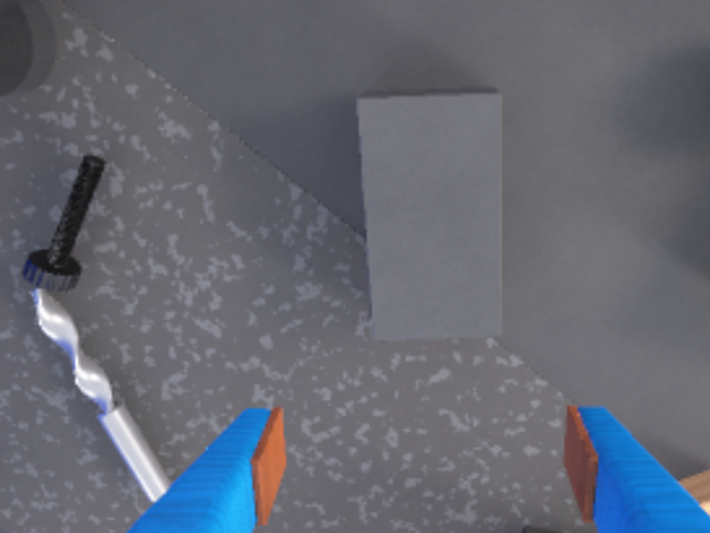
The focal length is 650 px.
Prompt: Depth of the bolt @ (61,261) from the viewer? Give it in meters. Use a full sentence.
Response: The depth of the bolt @ (61,261) is 0.267 m.

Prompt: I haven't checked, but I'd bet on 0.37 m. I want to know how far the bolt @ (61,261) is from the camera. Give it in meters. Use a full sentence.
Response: The z-distance from the camera to the bolt @ (61,261) is 0.267 m.

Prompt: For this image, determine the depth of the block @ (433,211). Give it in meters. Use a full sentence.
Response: The z-distance from the camera to the block @ (433,211) is 0.222 m.

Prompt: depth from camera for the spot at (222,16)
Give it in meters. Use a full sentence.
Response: In camera coordinates, the spot at (222,16) has a depth of 0.242 m.

